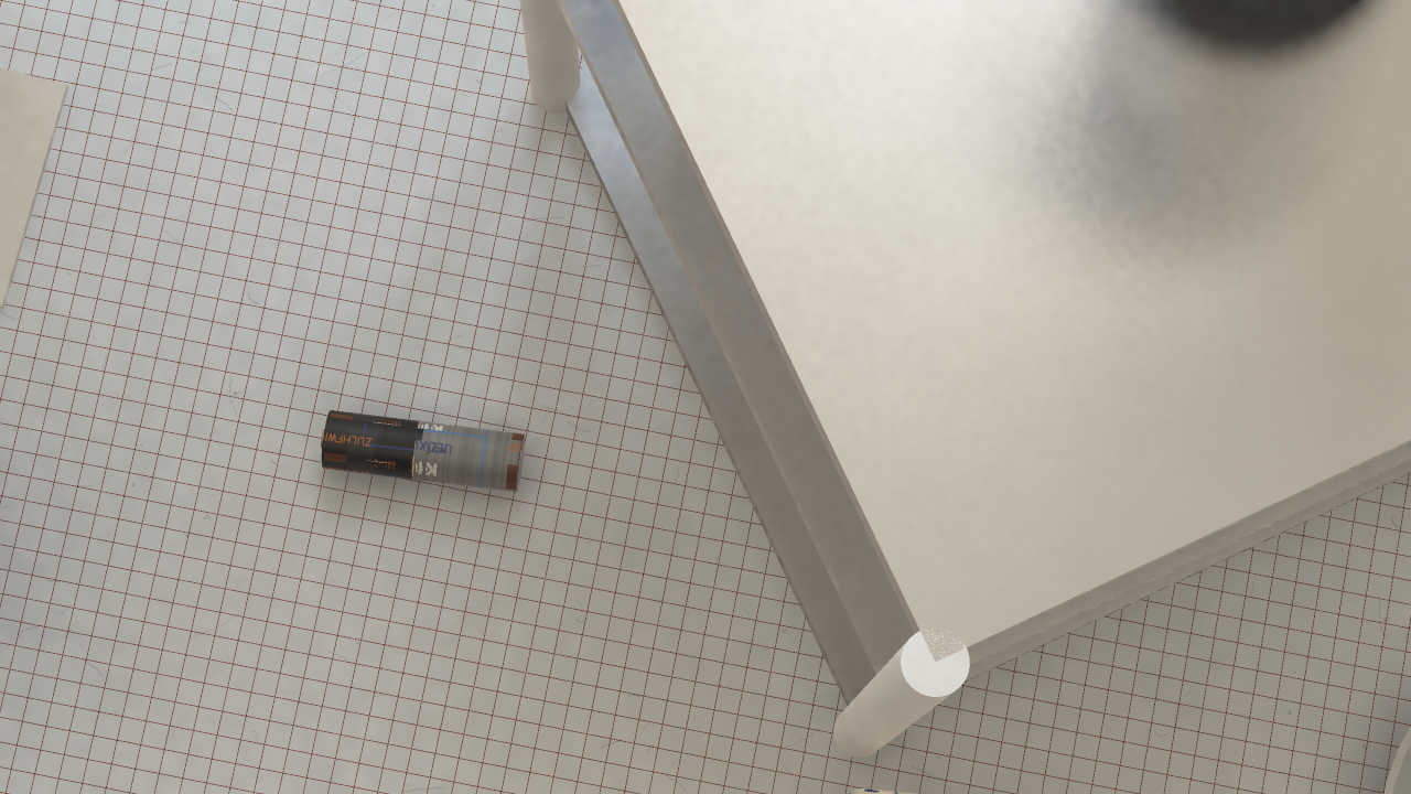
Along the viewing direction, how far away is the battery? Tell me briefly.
107.4 centimeters from the camera.
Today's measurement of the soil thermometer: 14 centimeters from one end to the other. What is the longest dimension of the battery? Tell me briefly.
It comes to about 7.1 centimeters.
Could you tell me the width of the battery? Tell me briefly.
That'd be about 2 centimeters.
